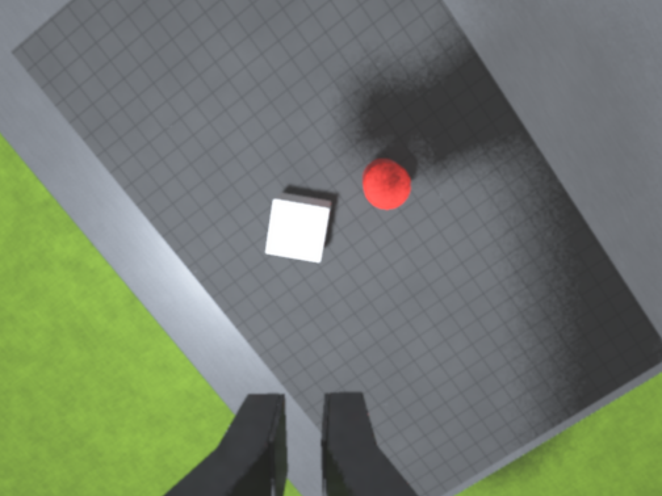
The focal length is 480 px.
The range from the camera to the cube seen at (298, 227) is 34 centimetres.
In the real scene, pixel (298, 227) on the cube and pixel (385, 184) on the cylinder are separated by 7 centimetres, point to point.
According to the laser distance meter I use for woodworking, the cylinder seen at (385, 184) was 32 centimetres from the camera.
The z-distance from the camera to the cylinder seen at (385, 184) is 32 centimetres.
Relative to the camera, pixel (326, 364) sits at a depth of 41 centimetres.
